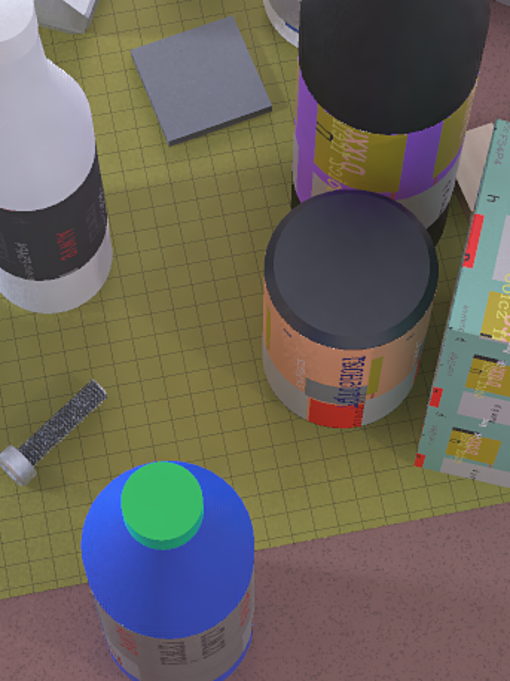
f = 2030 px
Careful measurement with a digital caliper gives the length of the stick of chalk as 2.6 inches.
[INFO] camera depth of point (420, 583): 36 inches
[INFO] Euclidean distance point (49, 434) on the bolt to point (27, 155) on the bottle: 6 inches
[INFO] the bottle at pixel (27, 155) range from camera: 33 inches
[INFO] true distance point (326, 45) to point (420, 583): 10 inches
